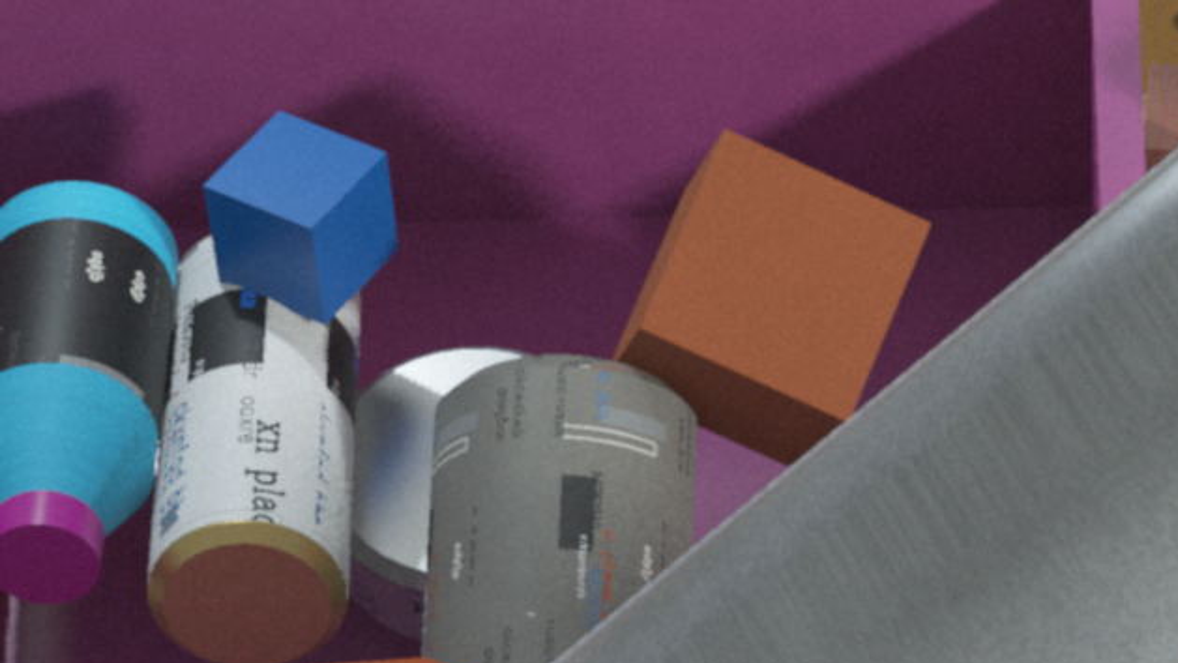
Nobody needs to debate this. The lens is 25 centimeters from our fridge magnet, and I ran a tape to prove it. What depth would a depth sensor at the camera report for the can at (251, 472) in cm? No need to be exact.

160

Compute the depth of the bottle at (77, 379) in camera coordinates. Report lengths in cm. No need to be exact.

160

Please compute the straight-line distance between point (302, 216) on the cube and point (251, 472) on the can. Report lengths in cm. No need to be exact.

8

